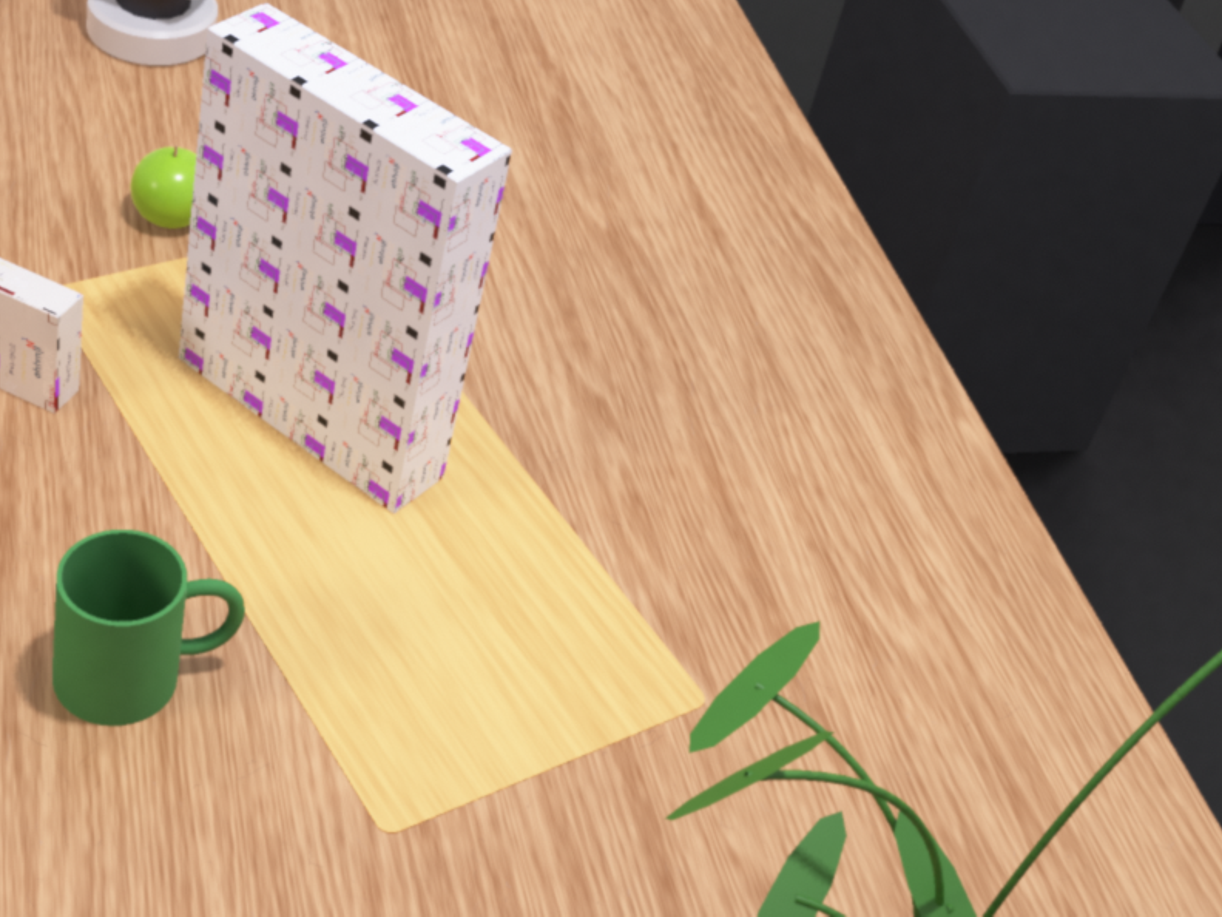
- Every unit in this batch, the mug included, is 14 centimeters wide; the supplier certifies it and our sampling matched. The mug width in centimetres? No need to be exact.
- 14 centimeters.
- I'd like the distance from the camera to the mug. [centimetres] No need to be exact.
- 145 centimeters.
